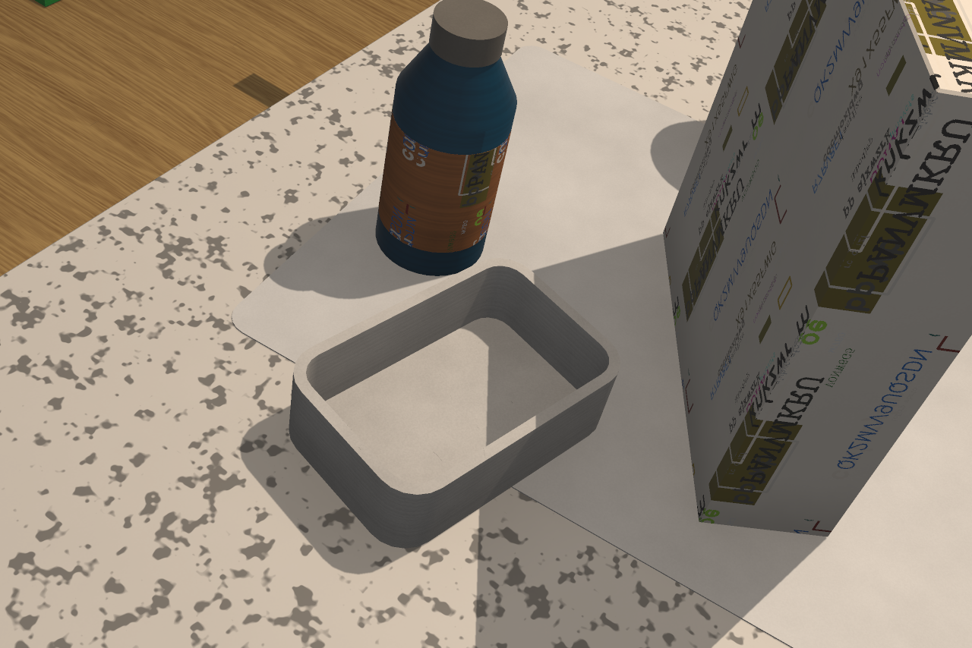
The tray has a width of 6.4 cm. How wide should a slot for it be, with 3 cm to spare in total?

9.4 cm

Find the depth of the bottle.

roughly 35.4 cm

